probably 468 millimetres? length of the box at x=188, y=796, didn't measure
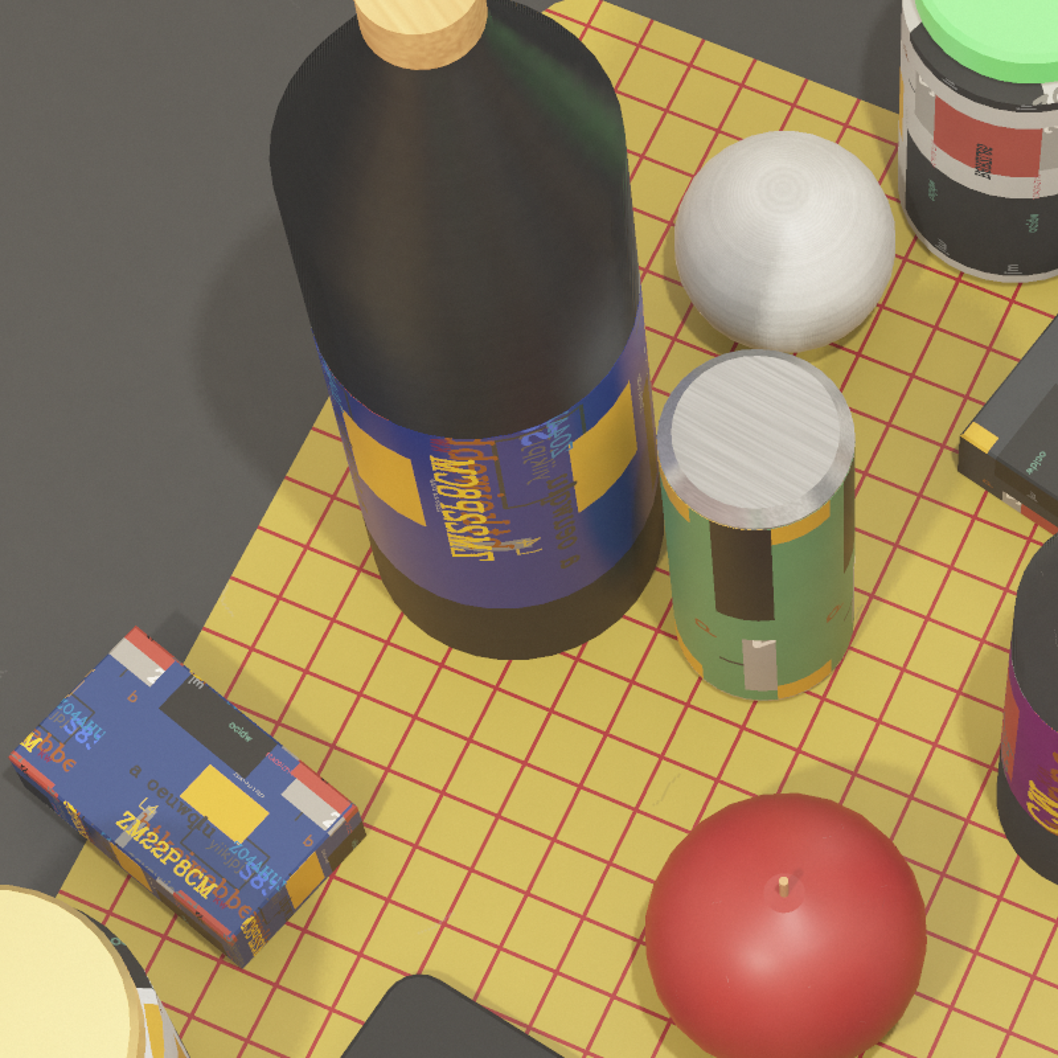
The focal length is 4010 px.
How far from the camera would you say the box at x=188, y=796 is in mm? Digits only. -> 1140
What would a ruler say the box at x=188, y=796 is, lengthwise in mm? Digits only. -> 91
